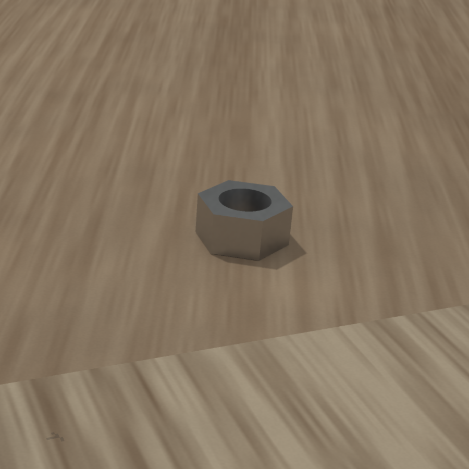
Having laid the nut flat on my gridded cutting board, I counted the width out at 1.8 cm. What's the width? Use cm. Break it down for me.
Real size = 1.8 cm, as given
There's nothing to calculate: the width is 1.8 cm.
